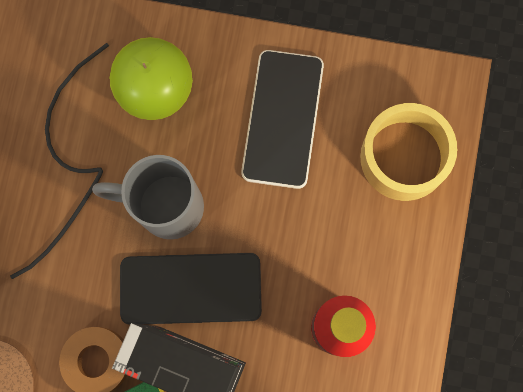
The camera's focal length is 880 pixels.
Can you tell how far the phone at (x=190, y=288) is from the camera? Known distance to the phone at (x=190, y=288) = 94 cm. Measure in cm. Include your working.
Depth ≈ 94.0 cm, as given
There's nothing to calculate: the depth is 94.0 cm.
